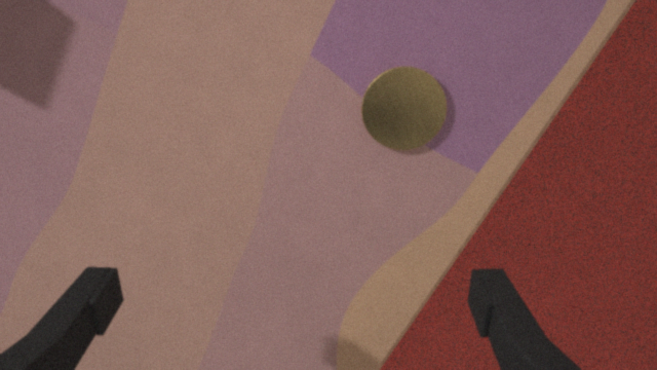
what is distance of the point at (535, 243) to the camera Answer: 34.2 in
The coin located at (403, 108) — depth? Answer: 5.9 in
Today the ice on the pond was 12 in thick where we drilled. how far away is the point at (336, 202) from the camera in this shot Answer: 6.5 in
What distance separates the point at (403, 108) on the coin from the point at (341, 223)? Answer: 1.7 in
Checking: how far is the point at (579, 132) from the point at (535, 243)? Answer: 7.7 in
